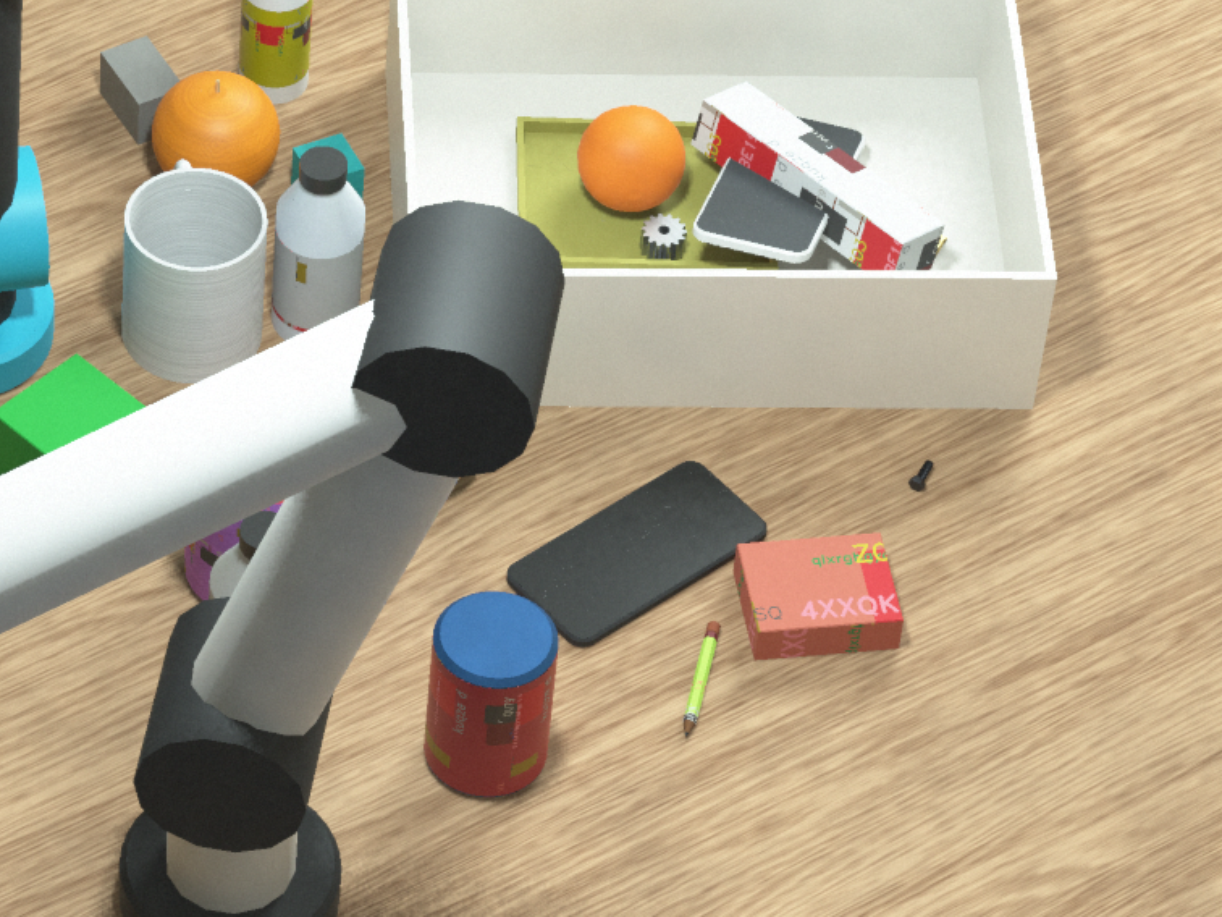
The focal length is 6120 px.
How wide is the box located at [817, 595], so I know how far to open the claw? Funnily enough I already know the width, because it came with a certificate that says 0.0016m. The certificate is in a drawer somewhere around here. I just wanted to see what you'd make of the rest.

I think there's been a mix-up: it looks like 0.09m, not 0.0016m.

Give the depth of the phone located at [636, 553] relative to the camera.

~3.77m

